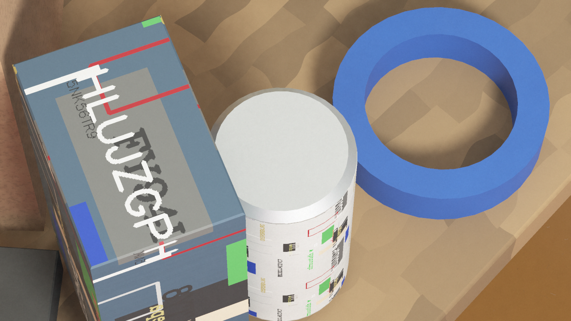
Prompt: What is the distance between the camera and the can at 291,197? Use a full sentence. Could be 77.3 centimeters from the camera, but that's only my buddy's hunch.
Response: The distance between the lens and the can at 291,197 is 82.8 centimeters.

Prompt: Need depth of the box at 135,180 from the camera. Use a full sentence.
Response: The box at 135,180 sits 77.2 centimeters from the camera.

